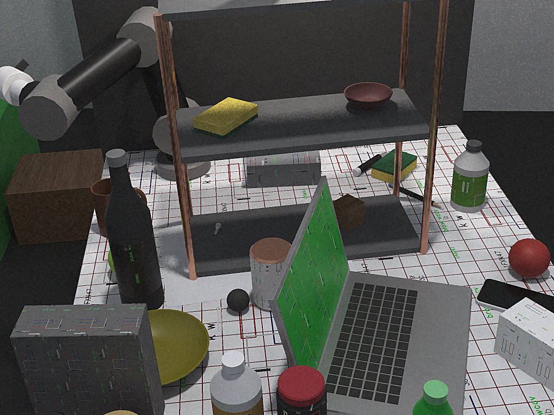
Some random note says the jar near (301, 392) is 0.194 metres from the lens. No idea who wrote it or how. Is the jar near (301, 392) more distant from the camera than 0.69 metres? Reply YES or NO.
YES

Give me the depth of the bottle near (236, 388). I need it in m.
0.933

